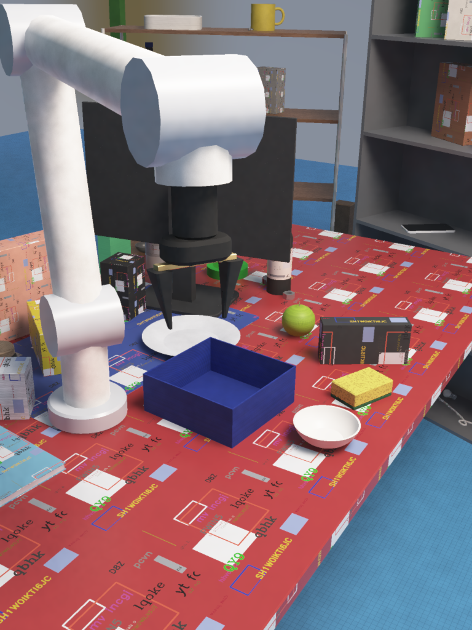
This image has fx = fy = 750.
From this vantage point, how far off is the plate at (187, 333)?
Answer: Looks like 1.6 m.
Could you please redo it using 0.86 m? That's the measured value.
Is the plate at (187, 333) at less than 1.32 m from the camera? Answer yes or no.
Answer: Yes.
